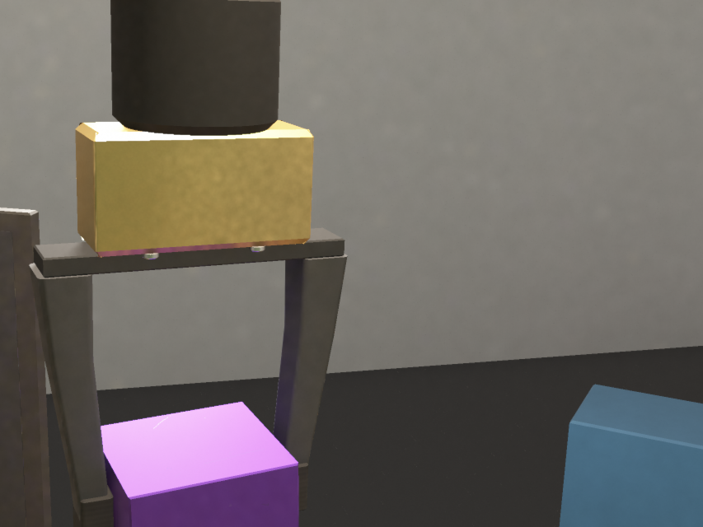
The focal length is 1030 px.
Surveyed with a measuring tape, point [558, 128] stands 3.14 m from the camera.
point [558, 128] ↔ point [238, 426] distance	2.981 m.
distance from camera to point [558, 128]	3.14 m.
